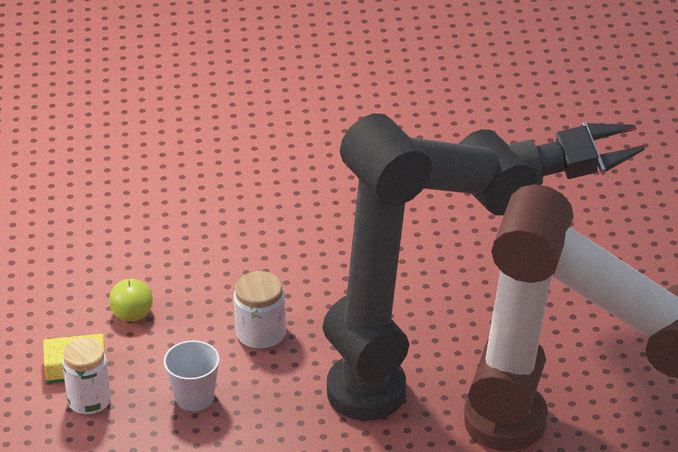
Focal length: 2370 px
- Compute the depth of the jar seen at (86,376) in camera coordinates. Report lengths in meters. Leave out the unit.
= 3.66
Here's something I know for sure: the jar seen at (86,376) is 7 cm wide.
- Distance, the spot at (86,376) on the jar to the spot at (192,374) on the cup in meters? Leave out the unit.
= 0.19
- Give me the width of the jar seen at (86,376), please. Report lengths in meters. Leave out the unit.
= 0.07
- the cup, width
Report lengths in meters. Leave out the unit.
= 0.08
